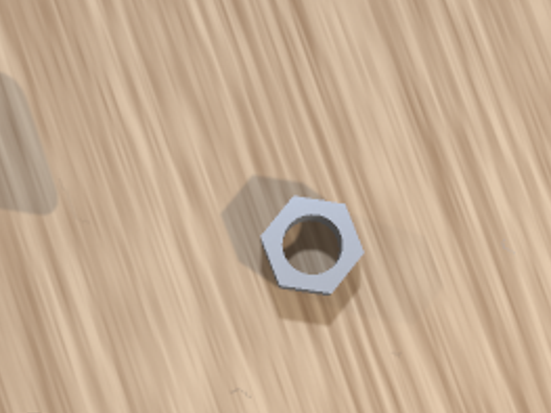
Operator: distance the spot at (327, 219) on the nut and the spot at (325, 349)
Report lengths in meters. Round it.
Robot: 0.03
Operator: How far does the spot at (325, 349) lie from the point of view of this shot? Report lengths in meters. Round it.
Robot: 0.22
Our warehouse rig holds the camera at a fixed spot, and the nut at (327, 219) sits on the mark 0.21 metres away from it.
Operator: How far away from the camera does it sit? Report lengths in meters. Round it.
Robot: 0.21
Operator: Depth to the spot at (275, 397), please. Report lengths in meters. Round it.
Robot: 0.21
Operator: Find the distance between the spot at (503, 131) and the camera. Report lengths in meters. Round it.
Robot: 0.22
